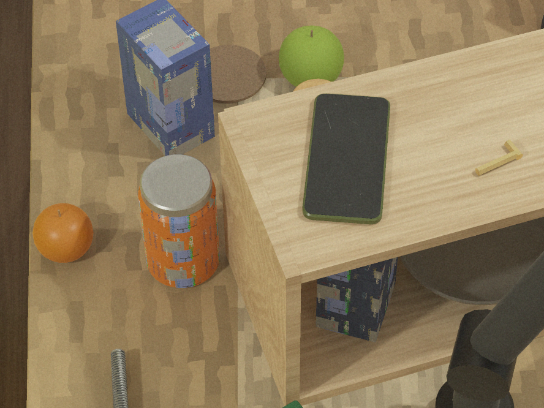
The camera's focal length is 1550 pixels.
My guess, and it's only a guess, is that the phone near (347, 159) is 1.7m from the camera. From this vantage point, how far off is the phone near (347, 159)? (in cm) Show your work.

Physical span ~ 7.6 cm
Endpoints: (308, 155), (386, 161)
Span in pixels = sqrt((386 - 308)**2 + (161 - 155)**2) = 78 px
Depth = focal length * physical span / span in pixels = 1550 * 7.6 / 78 = 151.0 cm
